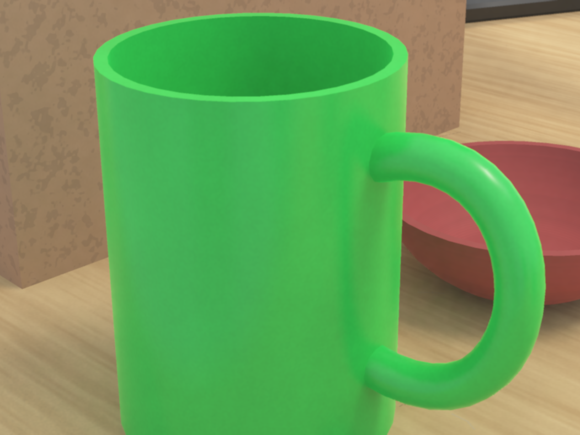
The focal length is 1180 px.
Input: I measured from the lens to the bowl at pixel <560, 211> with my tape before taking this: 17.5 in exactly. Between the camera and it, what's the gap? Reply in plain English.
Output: The bowl at pixel <560, 211> has a depth from the camera of 17.5 in.
